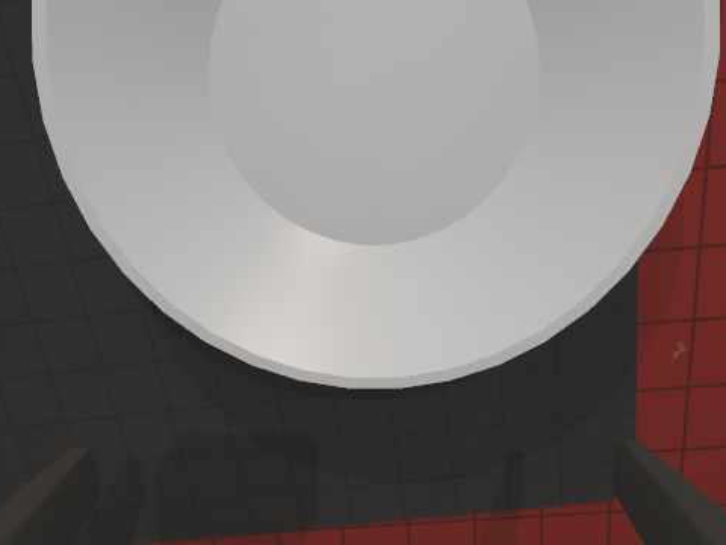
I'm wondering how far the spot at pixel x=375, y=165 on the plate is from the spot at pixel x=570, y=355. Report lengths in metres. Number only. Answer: 0.077
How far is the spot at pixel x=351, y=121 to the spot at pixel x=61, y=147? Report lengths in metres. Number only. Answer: 0.065
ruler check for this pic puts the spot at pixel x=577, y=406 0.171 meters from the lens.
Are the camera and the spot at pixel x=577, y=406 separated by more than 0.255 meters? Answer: No.
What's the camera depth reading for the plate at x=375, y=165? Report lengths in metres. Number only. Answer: 0.147
